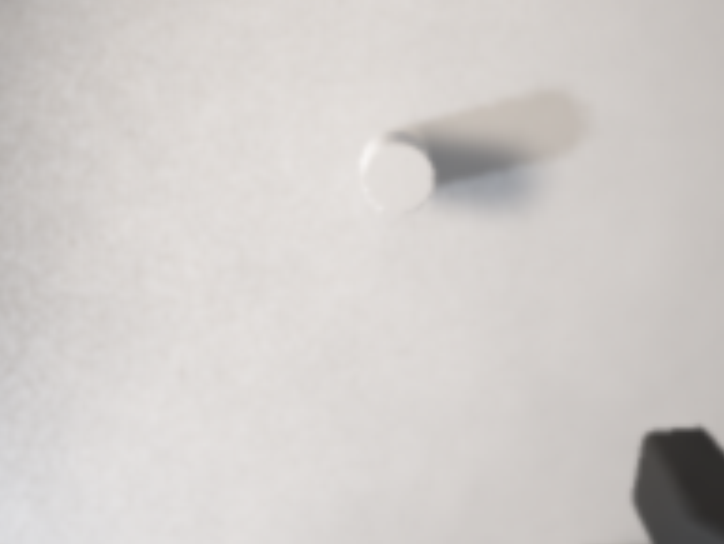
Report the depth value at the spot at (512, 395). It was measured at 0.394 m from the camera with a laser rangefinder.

0.394 m

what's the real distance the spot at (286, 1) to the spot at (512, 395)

0.218 m

